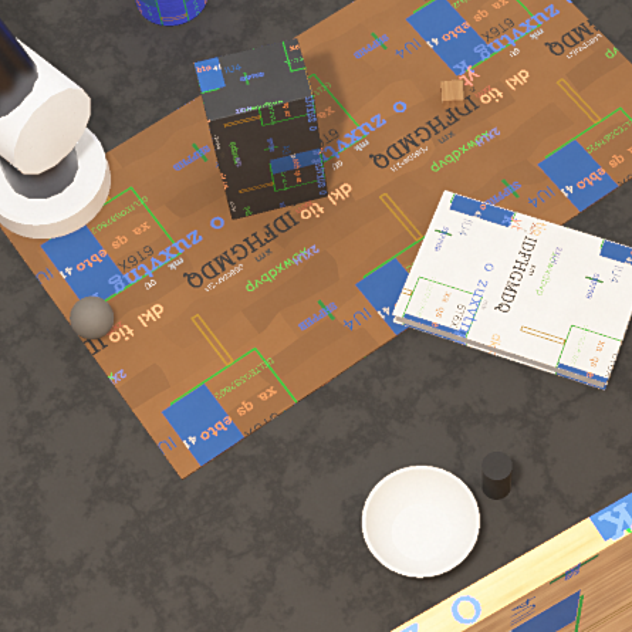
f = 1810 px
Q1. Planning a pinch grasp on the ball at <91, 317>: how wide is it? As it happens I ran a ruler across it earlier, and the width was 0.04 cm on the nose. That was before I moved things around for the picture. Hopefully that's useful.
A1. 0.04 cm can't be right. It looks like about 0.04 m.

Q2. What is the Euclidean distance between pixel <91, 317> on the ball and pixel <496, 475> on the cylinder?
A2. 0.39 m.

